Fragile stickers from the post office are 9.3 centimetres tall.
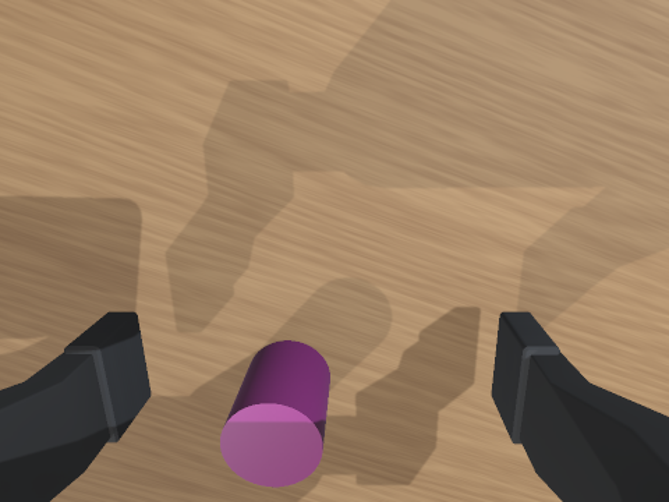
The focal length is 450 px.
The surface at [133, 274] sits 12 centimetres from the camera.
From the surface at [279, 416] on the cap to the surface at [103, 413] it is 3.6 centimetres.
